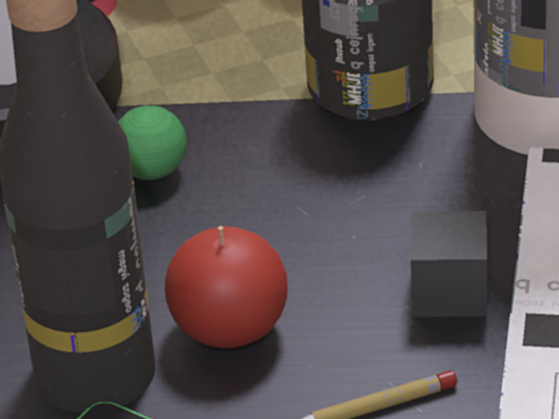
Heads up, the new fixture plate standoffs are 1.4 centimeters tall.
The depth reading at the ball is 130.8 centimeters.
